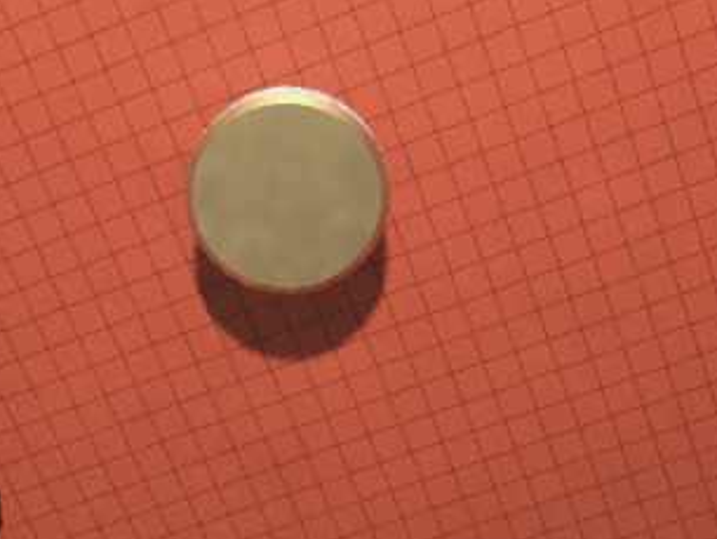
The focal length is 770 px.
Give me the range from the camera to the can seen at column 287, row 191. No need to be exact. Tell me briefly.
Approximately 31 cm.
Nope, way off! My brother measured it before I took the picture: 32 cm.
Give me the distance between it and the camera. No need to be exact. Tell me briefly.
The depth is 32 cm.
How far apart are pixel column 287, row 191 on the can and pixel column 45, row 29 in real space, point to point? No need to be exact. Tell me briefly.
14 cm
